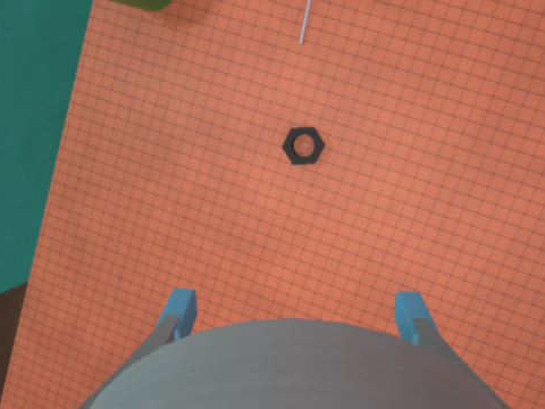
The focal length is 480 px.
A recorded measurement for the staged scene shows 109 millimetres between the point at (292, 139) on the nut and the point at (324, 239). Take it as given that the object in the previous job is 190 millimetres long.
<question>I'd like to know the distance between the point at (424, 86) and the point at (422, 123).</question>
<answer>34 millimetres</answer>
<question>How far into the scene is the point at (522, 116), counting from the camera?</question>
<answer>444 millimetres</answer>
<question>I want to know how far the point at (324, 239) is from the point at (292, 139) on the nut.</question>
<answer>109 millimetres</answer>
